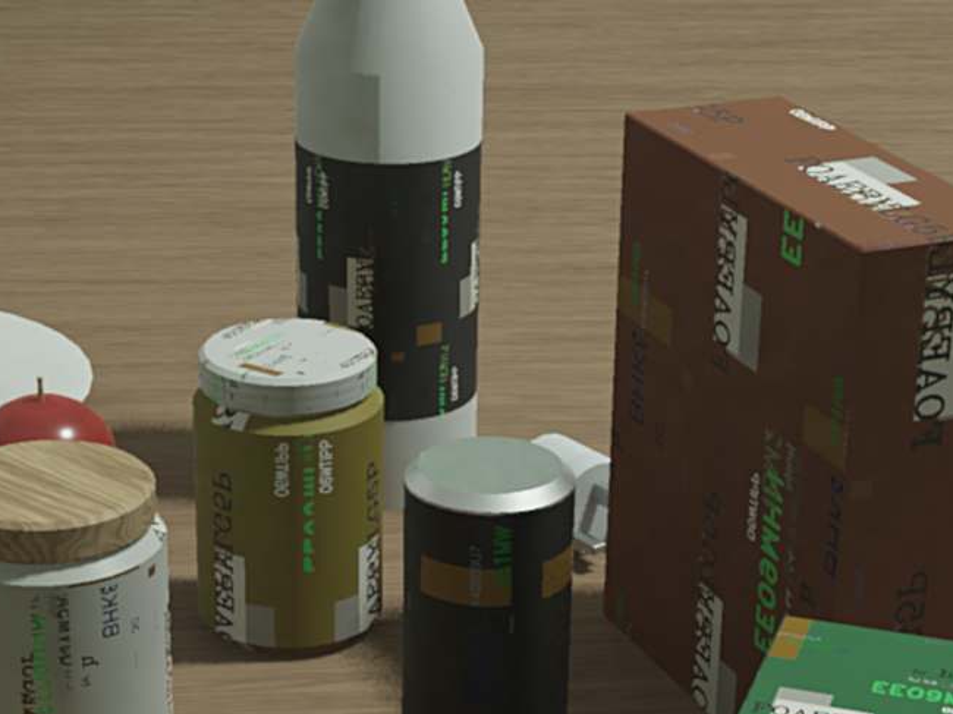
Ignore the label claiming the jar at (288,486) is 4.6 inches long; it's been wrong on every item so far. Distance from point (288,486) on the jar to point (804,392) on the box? 8 inches
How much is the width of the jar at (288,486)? 2.7 inches
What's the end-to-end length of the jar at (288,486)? 4.9 inches
